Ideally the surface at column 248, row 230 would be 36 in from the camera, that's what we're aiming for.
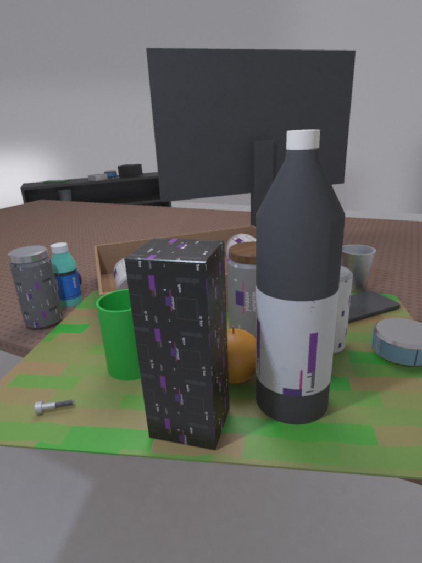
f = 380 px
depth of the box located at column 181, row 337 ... 14.1 in
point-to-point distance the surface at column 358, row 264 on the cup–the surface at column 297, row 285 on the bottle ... 16 in
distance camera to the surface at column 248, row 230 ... 38.5 in
